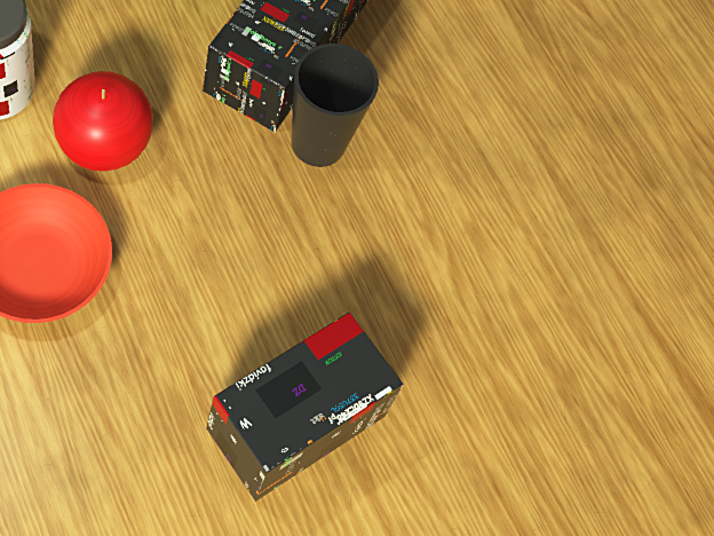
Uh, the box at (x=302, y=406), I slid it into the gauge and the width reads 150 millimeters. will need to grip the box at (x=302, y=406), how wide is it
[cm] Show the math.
Real size ~ 15.0 cm (from the question)
No estimate is needed, so the answer is 15.0 cm.
